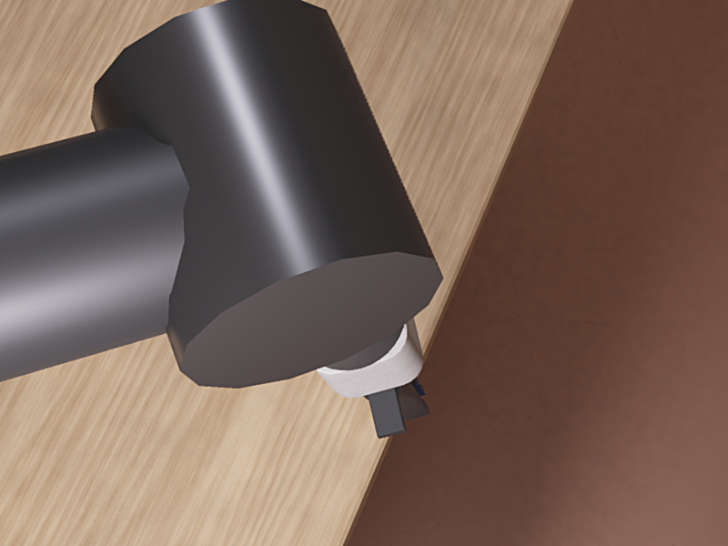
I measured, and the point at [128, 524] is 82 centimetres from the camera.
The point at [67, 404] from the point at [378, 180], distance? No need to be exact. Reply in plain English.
Going straight from the point at [67, 404] to the point at [378, 180] covers 43 centimetres.

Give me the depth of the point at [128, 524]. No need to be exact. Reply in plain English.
The depth of the point at [128, 524] is 82 centimetres.

